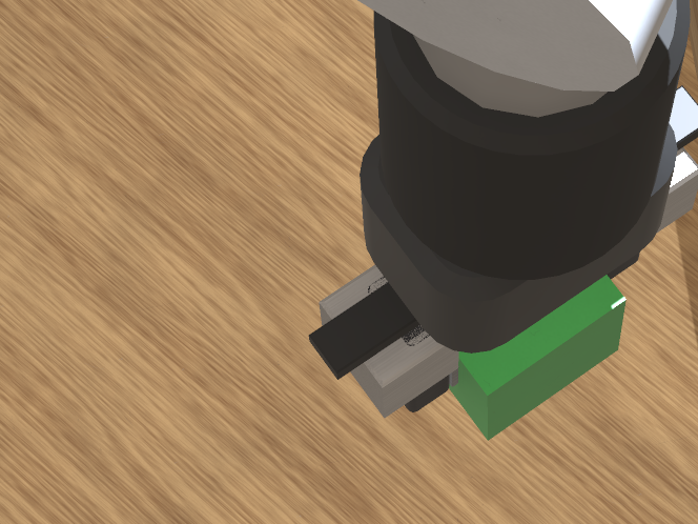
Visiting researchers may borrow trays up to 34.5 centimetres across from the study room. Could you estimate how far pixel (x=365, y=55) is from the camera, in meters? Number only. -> 1.794
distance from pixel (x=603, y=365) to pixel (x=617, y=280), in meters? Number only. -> 0.063
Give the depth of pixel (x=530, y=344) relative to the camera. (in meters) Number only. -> 0.643
